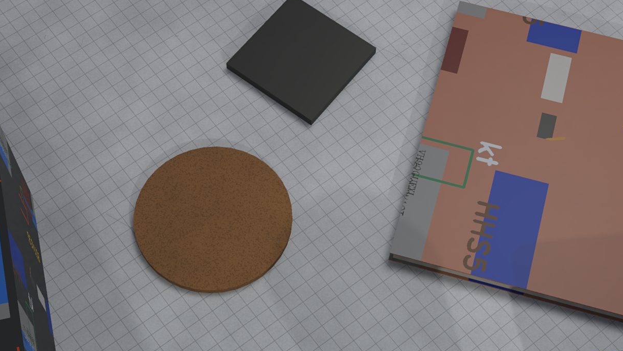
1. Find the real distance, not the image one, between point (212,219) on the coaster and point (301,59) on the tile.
11.3 cm
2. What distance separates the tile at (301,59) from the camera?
66.1 cm
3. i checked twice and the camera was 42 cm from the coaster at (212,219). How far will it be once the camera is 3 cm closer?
39 cm
